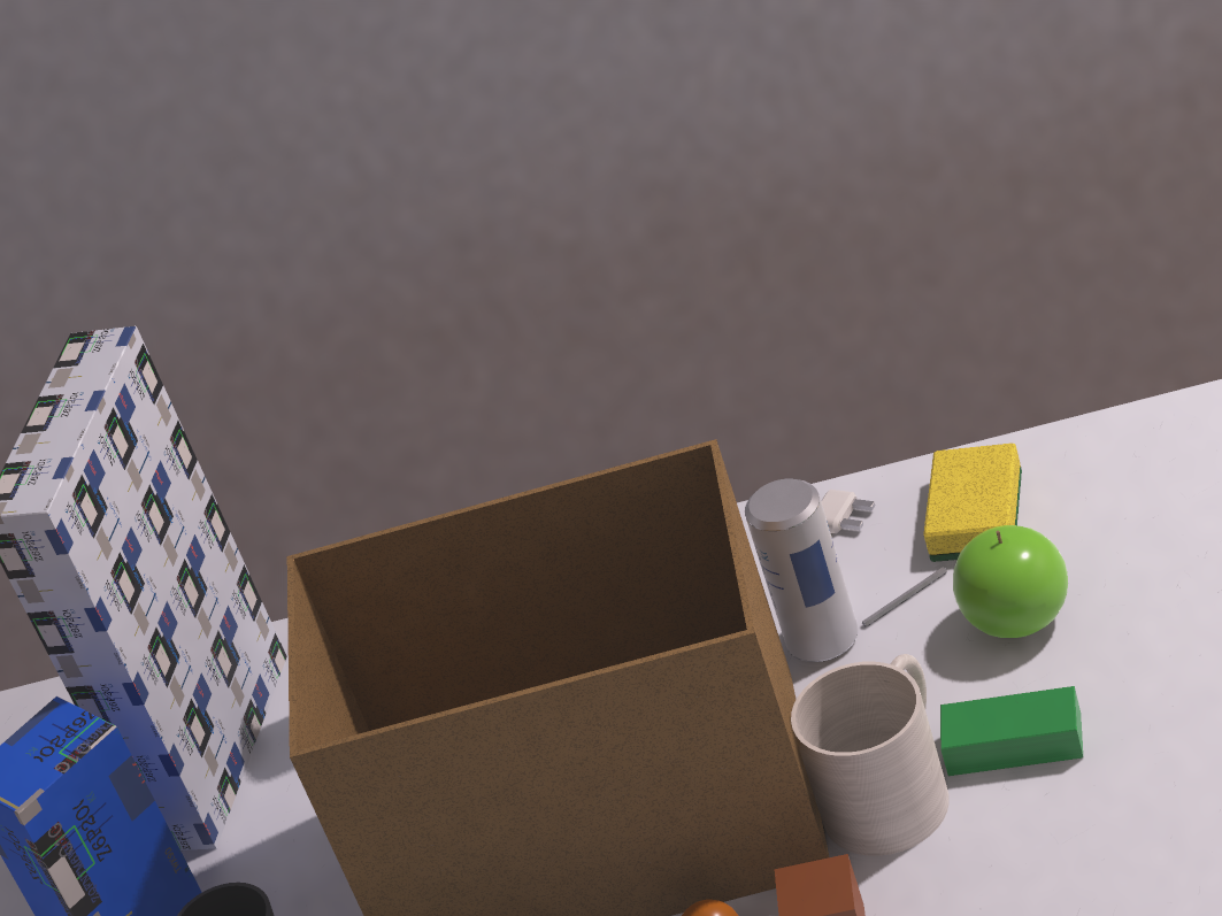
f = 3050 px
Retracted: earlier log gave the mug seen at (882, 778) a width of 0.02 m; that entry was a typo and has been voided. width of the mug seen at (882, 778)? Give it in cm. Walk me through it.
Depth ≈ 198.3 cm
Opposite edges: (806, 772), (934, 745)
Apparent size = √((934 − 806)² + (772 − 745)²) = 131 px
Physical size = depth × apparent size ÷ focal length = 198.3 × 131 ÷ 3050 = 8.5 cm
